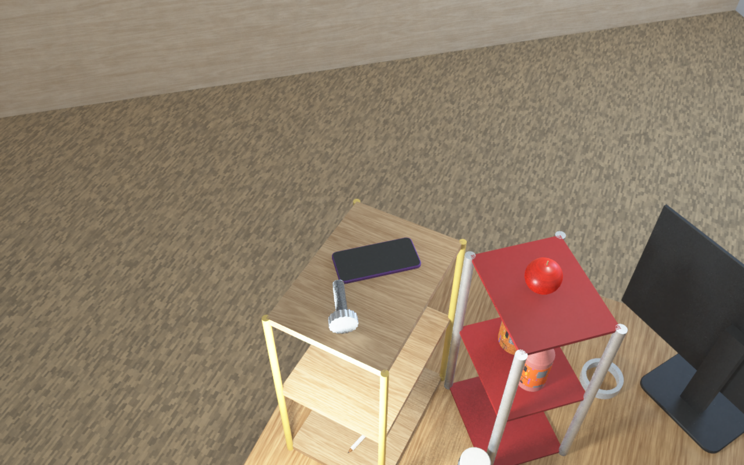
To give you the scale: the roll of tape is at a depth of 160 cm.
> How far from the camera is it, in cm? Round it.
160 cm from the camera.
